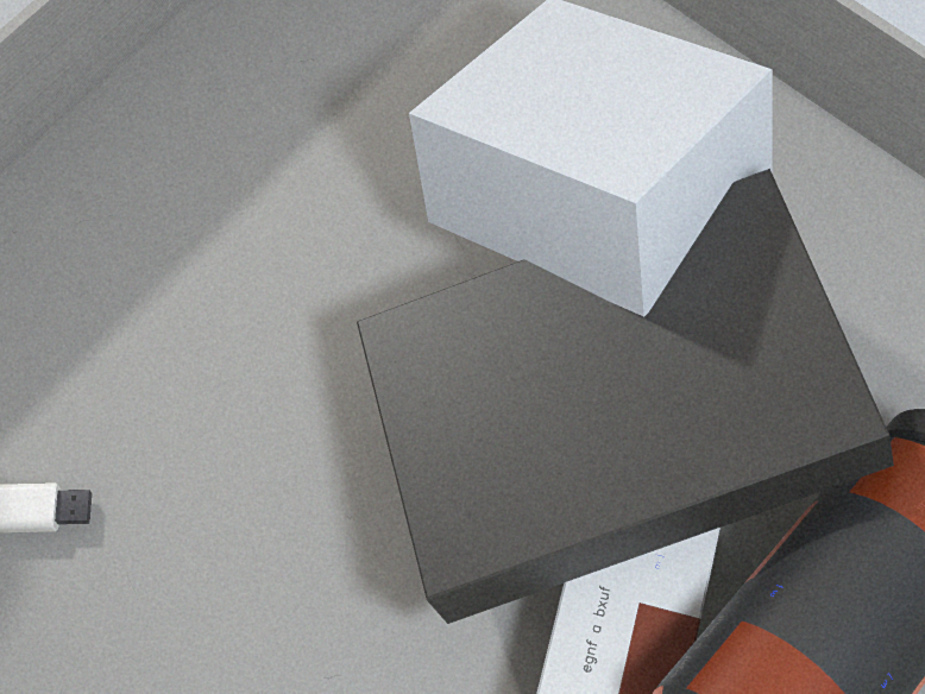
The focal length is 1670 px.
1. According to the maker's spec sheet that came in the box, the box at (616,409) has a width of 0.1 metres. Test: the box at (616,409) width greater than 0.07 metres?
Yes.
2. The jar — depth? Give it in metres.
0.55 metres.
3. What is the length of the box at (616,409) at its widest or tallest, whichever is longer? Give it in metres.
0.16 metres.
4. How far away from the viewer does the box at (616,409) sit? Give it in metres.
0.58 metres.
